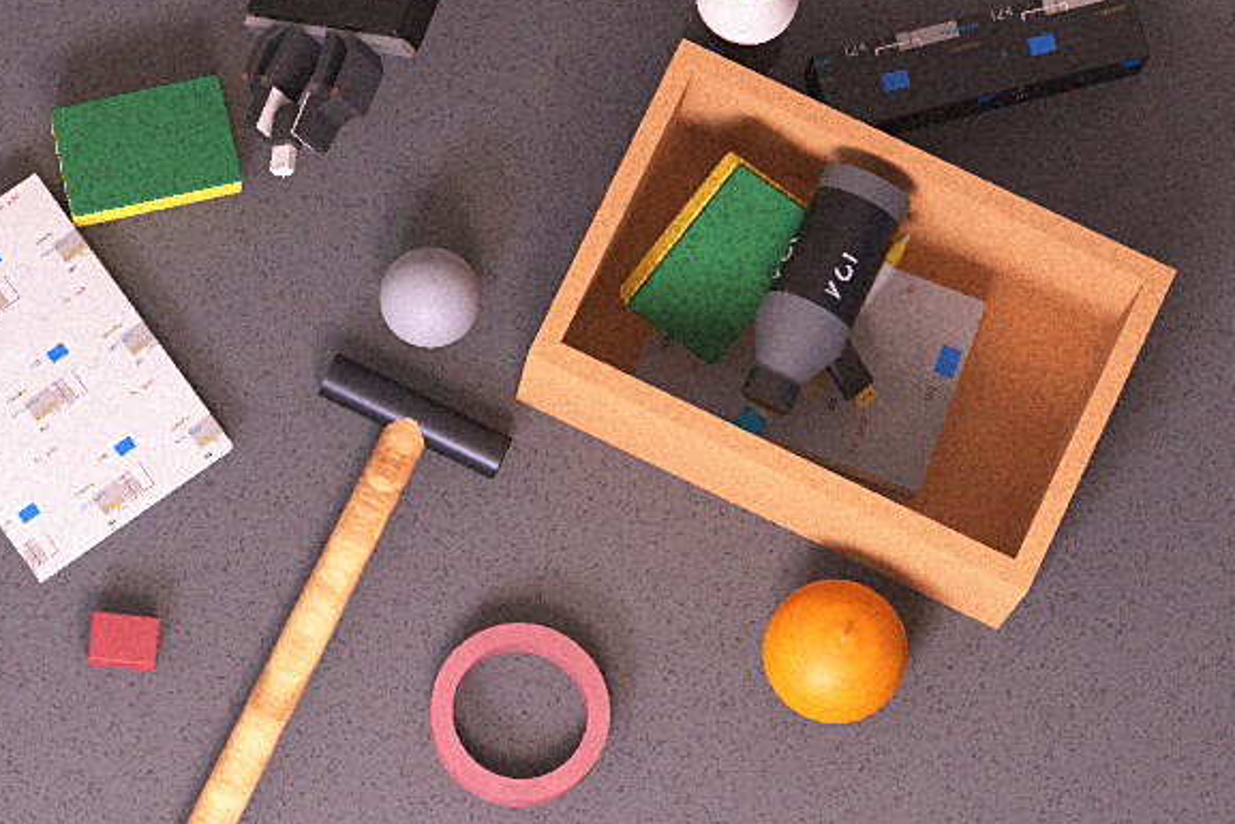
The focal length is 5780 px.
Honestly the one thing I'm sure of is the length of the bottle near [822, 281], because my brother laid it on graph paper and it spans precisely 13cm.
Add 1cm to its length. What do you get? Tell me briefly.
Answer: That would be 14cm.
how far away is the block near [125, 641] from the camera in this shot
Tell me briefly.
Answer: 290cm from the camera.
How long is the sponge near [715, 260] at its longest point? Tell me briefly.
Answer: It's 9cm long.
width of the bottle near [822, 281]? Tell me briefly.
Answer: 4cm
